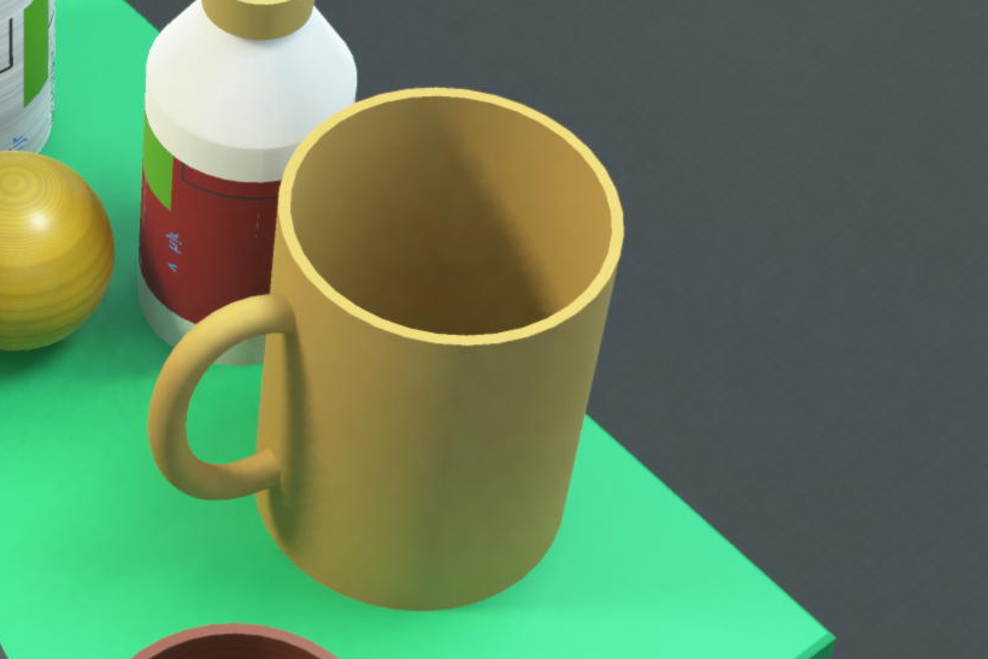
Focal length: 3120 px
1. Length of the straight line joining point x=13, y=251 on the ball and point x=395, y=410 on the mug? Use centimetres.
13.2 cm
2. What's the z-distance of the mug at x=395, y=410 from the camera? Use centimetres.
78.5 cm
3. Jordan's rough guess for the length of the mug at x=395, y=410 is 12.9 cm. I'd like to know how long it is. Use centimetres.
14.2 cm
